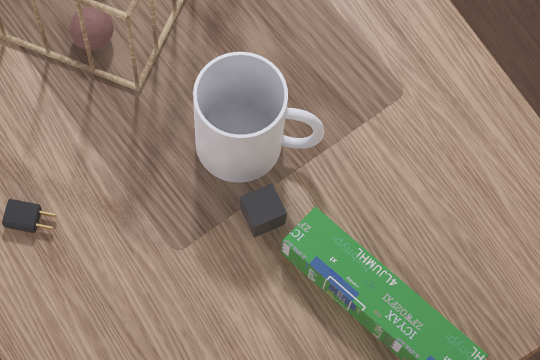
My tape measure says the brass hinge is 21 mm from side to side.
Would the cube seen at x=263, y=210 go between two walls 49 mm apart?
yep
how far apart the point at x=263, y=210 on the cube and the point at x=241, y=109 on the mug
118 mm
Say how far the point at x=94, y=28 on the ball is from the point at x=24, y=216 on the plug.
192 mm
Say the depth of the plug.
1066 mm
